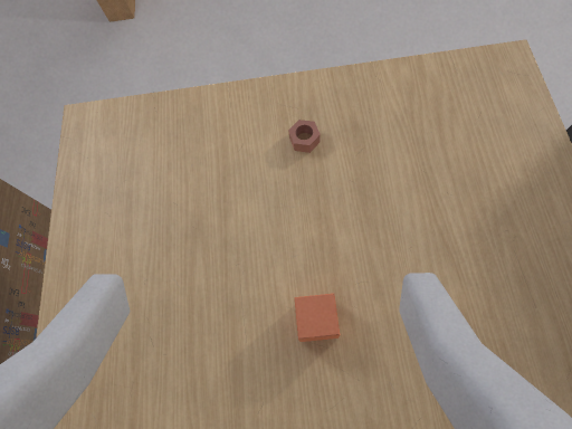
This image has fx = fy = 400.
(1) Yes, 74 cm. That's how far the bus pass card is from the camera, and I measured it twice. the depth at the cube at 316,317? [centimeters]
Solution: 36 cm.
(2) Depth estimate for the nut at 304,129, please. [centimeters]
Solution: 47 cm.
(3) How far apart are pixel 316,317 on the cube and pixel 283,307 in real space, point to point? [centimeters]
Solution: 5 cm.
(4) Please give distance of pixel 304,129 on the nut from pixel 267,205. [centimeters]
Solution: 10 cm.
